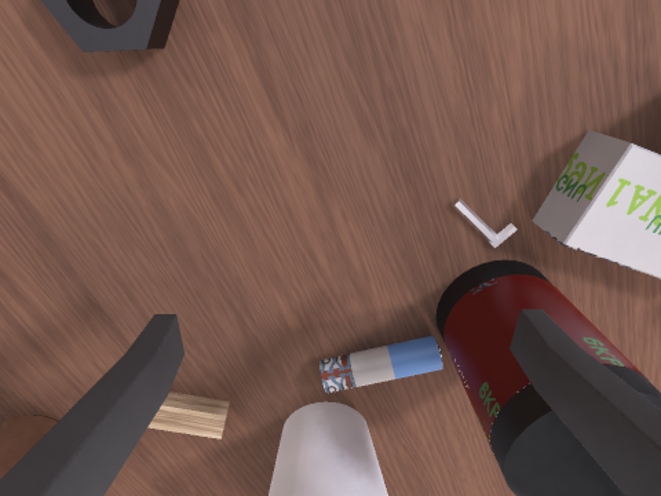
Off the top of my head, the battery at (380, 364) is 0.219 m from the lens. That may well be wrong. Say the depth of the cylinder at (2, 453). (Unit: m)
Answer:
0.22
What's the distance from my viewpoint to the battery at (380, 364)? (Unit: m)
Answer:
0.218
